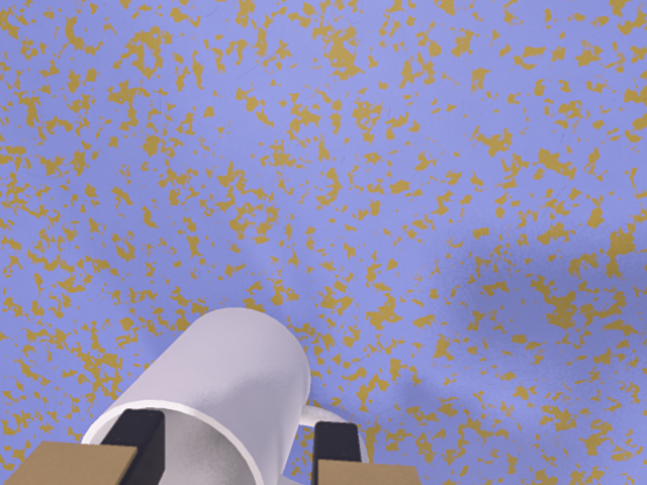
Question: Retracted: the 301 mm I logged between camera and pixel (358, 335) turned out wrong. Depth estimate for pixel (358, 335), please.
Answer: about 283 mm

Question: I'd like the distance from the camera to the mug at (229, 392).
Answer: about 213 mm

